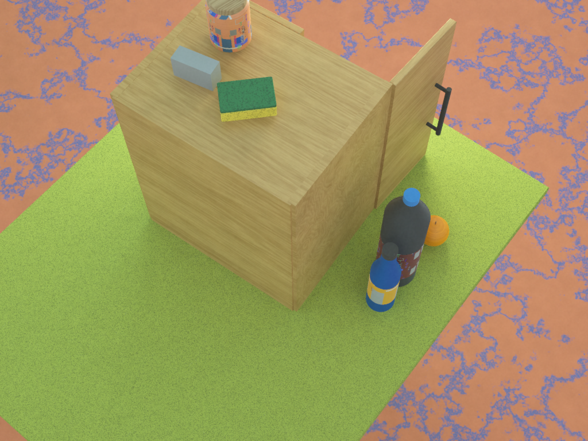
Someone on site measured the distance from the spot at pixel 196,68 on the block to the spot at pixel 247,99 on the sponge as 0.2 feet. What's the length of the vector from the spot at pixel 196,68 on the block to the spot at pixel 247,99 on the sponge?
According to the information above, 0.2 feet.
